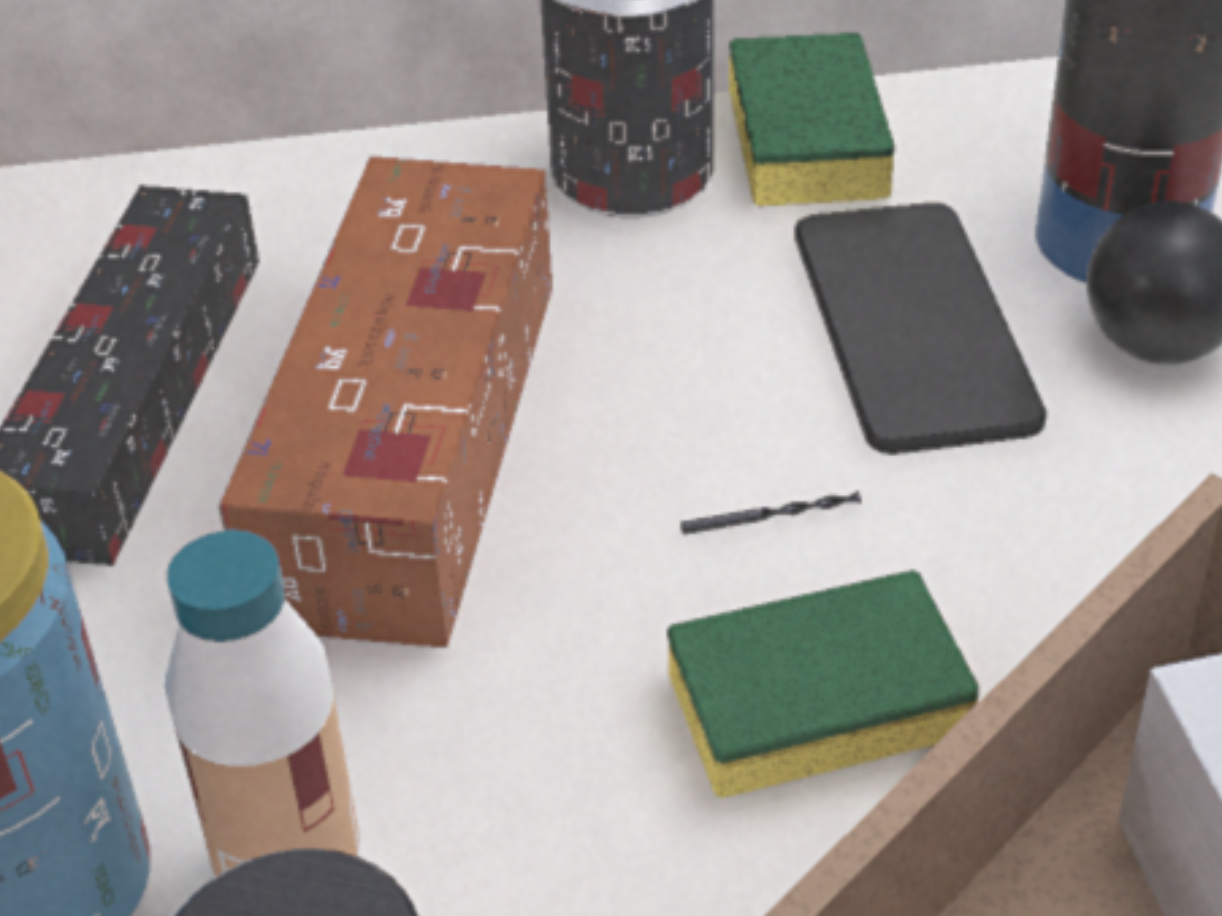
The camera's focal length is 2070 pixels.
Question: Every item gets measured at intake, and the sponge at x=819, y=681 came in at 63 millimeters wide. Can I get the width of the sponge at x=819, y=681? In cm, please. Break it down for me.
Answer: Actual span ≈ 6.3 cm (as stated)
Answer: 6.3 cm
